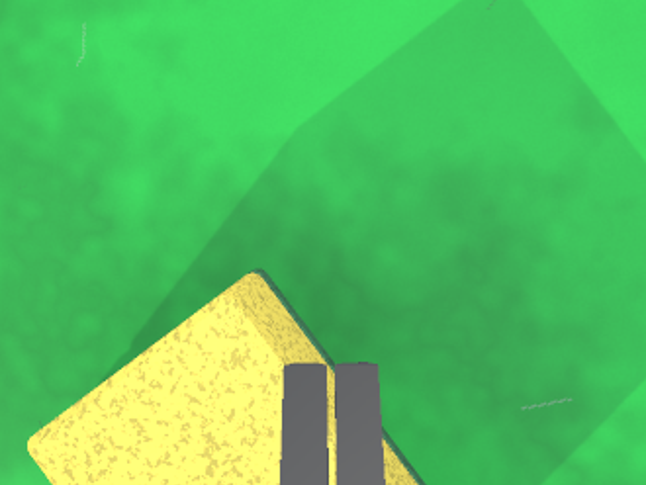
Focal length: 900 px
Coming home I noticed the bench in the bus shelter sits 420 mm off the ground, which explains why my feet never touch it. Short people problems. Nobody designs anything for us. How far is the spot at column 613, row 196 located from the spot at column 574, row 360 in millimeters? 42 millimeters
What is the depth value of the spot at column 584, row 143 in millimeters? 218 millimeters
